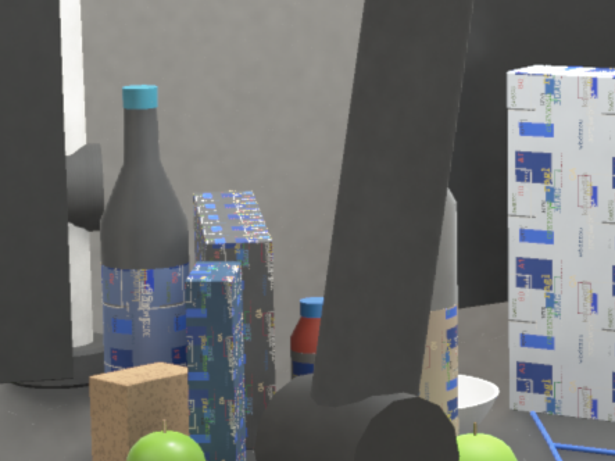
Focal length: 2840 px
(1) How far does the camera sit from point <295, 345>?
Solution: Approximately 2.49 meters.
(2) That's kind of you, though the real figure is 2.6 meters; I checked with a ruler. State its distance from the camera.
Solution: The depth is 2.6 meters.
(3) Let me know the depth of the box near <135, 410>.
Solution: Depth: 2.42 meters.
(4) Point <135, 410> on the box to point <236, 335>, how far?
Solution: It comes to 0.12 meters.
